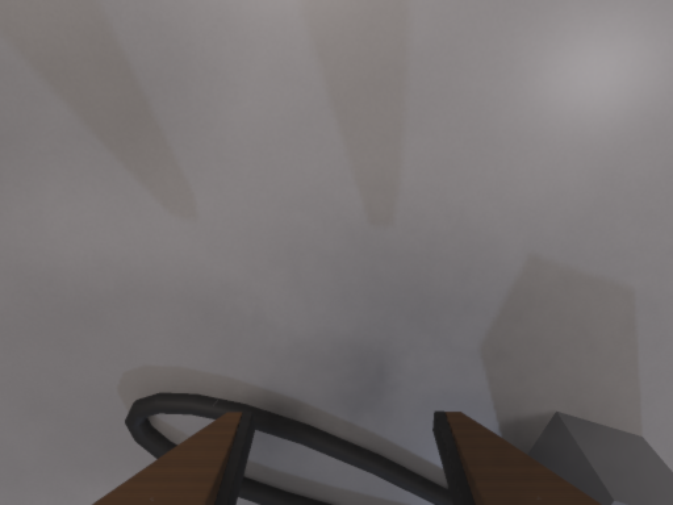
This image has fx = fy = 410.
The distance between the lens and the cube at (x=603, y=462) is 0.107 m.
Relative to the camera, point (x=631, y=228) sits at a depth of 0.101 m.
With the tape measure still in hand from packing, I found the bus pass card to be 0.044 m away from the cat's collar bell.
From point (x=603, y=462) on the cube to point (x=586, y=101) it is 0.091 m.
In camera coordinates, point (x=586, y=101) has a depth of 0.091 m.
